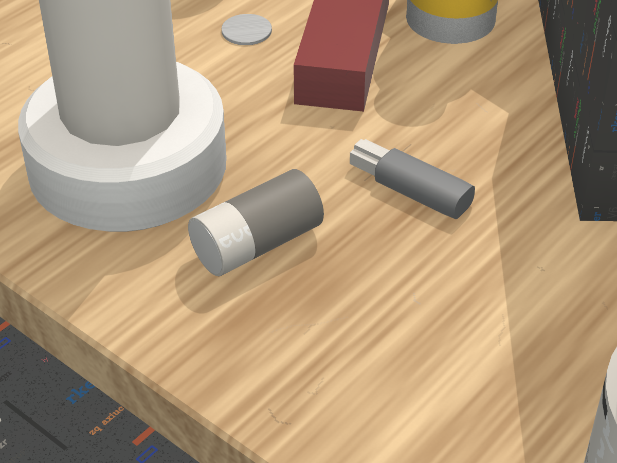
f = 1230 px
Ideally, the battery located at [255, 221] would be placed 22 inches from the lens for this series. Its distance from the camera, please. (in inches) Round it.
approximately 19 inches
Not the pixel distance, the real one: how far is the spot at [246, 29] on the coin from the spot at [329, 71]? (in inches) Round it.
approximately 3 inches
